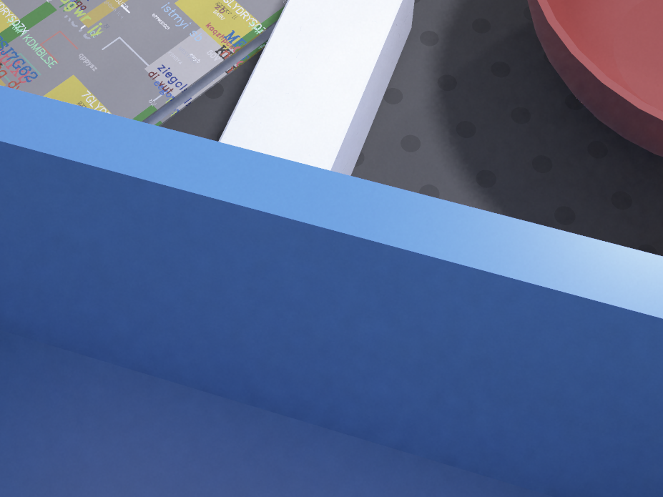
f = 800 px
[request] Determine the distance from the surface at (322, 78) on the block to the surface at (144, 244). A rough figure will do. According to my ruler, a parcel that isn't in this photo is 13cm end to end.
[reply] 15cm
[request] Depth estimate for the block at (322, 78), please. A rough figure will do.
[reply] 29cm
